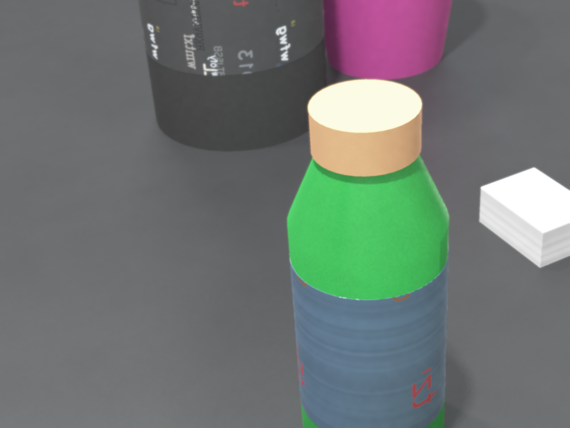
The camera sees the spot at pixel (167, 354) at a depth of 0.378 m.
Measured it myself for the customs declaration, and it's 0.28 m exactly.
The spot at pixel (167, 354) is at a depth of 0.28 m.
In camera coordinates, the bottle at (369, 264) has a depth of 0.206 m.
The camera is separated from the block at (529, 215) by 0.302 m.
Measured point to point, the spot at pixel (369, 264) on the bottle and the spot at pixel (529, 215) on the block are 0.11 m apart.
